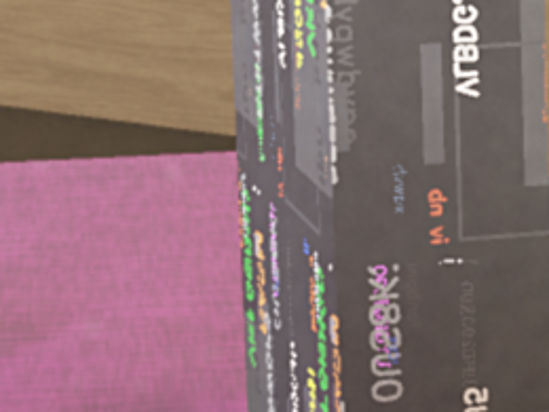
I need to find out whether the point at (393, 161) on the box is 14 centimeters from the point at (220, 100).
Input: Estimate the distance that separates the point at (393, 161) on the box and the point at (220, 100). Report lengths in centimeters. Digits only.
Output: 397.8
